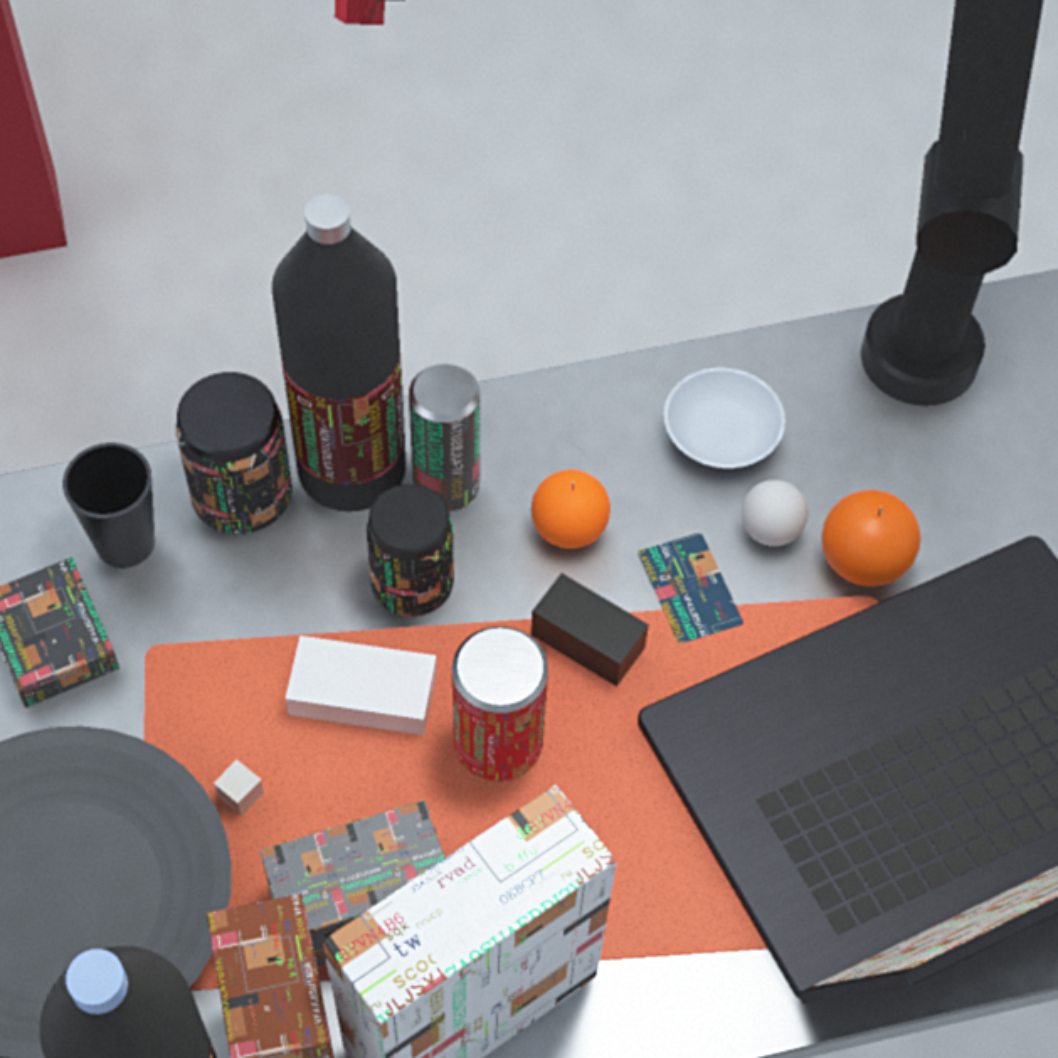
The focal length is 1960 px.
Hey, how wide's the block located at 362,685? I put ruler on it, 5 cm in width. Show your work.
True size = 5.0 cm (given)
So the width is 5.0 cm.
